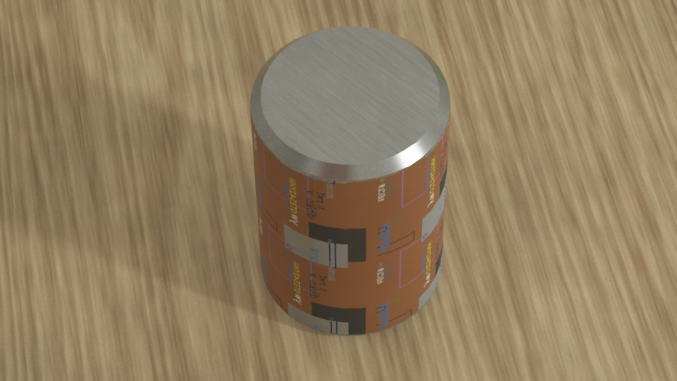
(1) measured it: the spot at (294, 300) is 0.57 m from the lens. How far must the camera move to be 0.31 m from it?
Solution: 0.26 m
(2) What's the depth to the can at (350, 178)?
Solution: 0.516 m
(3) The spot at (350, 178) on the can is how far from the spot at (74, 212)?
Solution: 0.124 m
